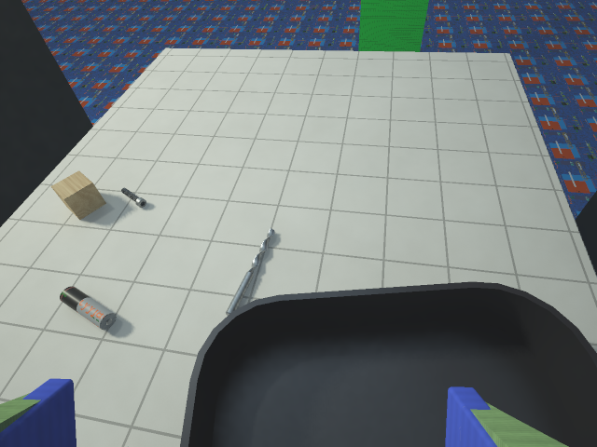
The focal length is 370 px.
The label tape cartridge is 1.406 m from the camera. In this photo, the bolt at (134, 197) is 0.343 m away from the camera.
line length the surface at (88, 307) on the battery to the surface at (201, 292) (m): 0.078
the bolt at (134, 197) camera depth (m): 0.343
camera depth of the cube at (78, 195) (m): 0.325
